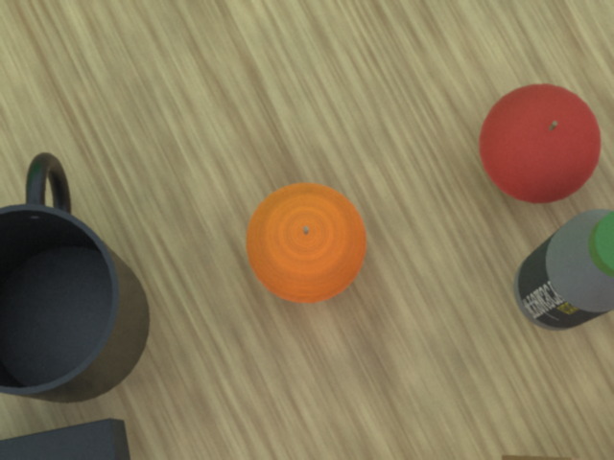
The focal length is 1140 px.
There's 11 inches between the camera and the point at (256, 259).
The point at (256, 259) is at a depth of 11 inches.
